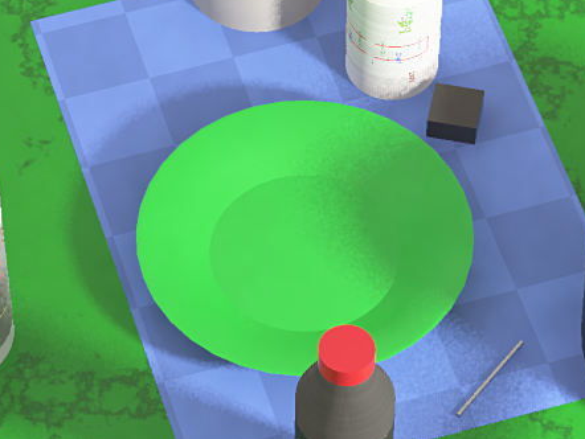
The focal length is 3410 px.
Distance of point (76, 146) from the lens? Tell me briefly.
About 2.04 m from the camera.
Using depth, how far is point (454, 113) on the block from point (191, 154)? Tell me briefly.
The distance is about 0.16 m.
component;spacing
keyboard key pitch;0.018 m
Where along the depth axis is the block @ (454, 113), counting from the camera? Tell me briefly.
Maybe 2.04 m.
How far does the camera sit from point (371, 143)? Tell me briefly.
It's about 2.02 m away.
